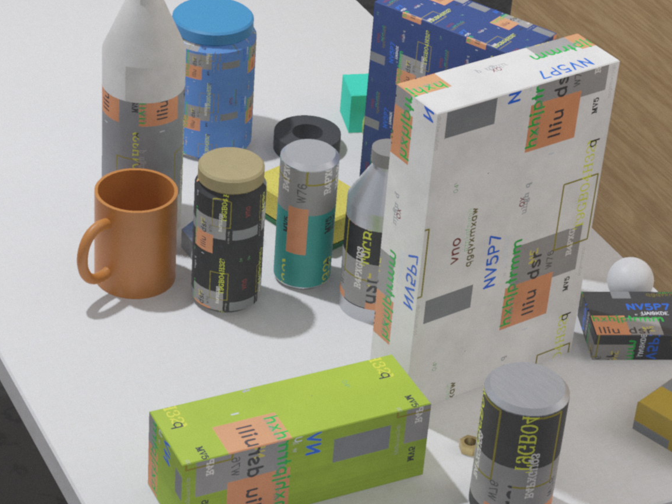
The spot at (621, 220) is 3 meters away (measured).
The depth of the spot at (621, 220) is 3 meters.
